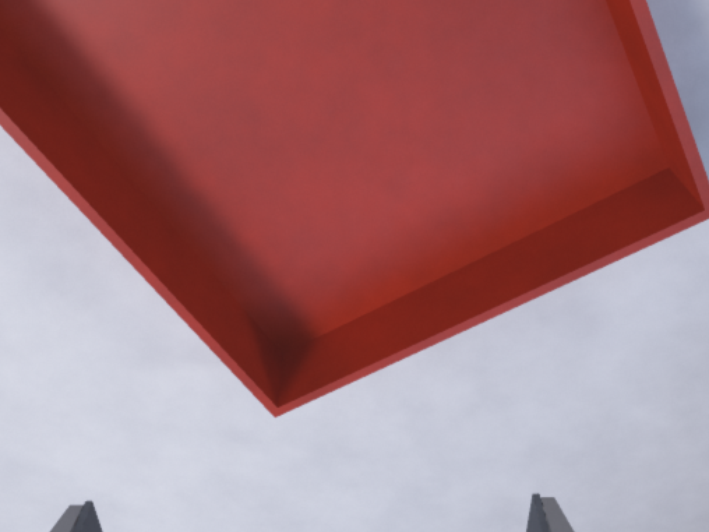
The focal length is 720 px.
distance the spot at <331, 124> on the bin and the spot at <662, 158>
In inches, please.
7.1

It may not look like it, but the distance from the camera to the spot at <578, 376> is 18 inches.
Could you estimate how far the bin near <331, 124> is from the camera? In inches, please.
14.1

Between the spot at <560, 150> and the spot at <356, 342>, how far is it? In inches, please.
5.9

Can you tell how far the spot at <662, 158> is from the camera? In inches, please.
14.6

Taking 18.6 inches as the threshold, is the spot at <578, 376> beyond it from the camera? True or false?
false

